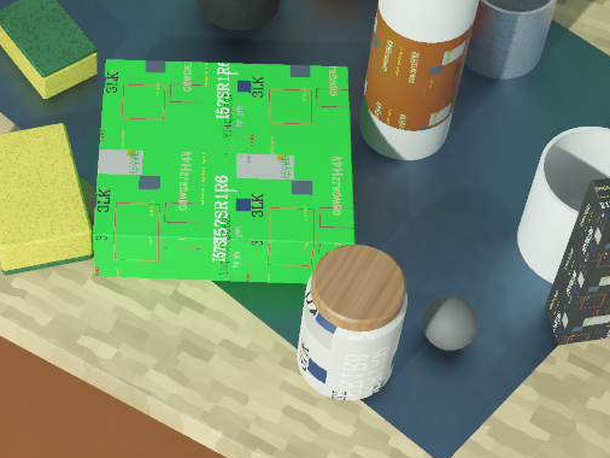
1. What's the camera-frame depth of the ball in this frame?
1.25 m
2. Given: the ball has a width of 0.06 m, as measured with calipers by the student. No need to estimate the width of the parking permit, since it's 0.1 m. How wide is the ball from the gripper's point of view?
0.06 m
